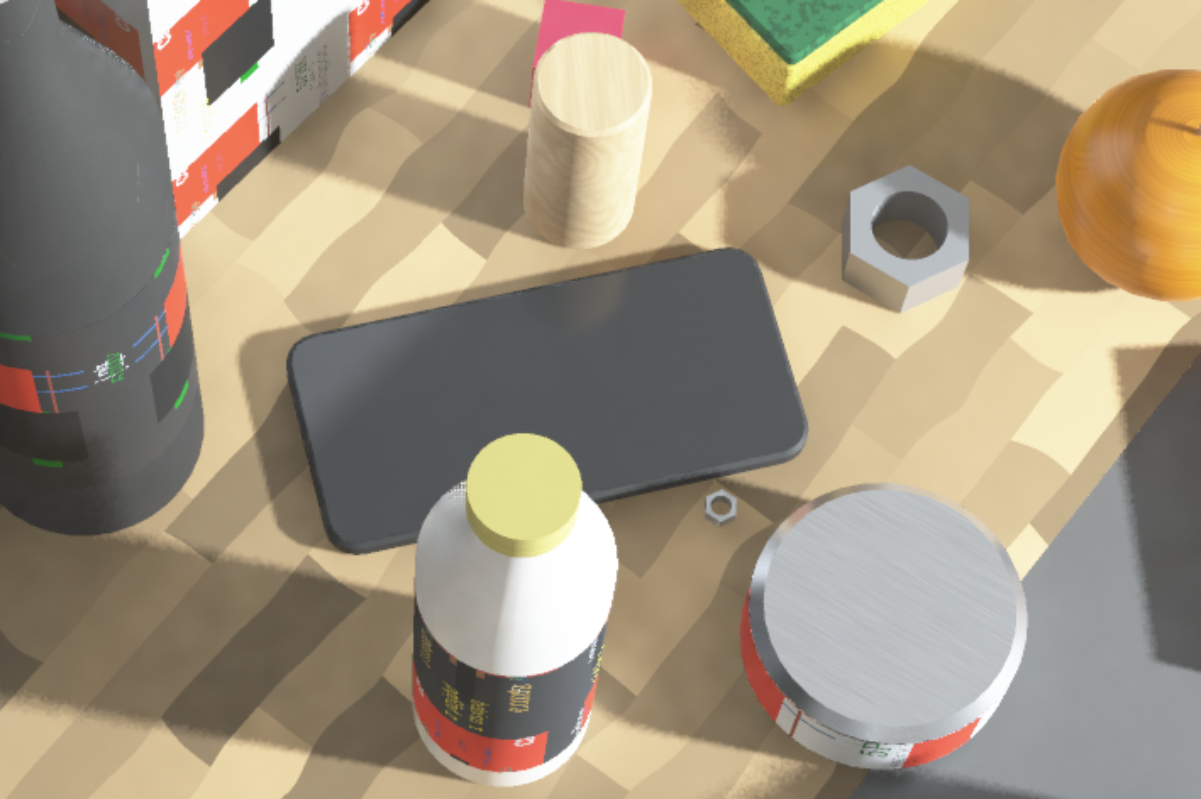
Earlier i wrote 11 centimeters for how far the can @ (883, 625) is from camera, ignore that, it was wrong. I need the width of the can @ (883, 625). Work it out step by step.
Distance: about 94.8 cm
Endpoints: (756, 563), (1006, 688)
Size in the image = sqrt((1006 - 756)^2 + (688 - 563)^2) = 280 px
Focal length: about 3120 px
Physical size = distance * size in the image / focal length = 94.8 * 280 / 3120 = 8.5 cm
